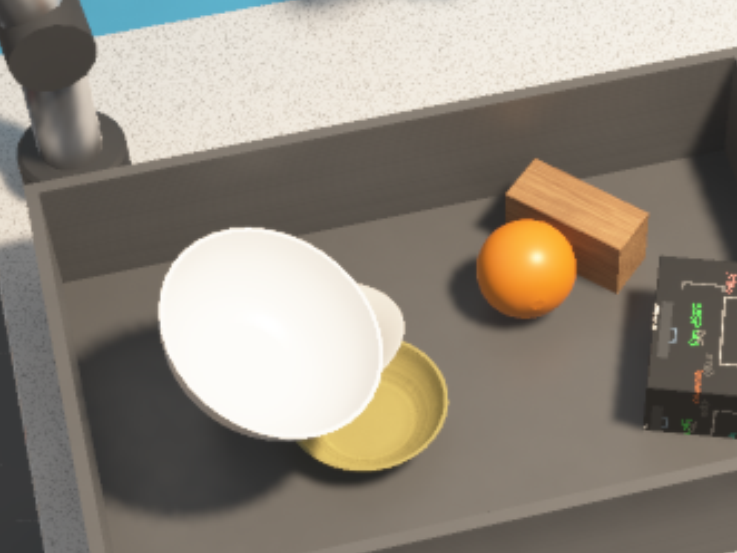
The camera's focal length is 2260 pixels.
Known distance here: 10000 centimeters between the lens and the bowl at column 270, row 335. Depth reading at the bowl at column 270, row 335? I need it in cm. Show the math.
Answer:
10000 centimeters can't be right, so I'll go by the picture.
Physical span ≈ 16.6 cm
Edge pixels: (161, 334), (379, 334)
Span in pixels = 379 − 161 = 218 px
Depth = focal length × physical span / span in pixels = 2260 × 16.6 / 218 = 172.1 cm
